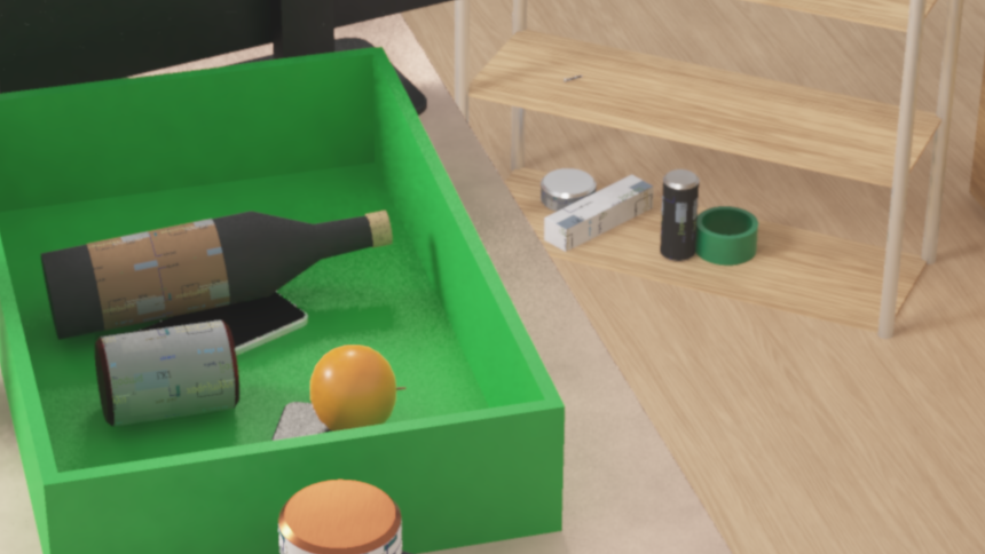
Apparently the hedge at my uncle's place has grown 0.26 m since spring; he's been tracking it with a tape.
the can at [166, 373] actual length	0.12 m
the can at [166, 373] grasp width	0.07 m
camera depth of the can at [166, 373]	2.35 m
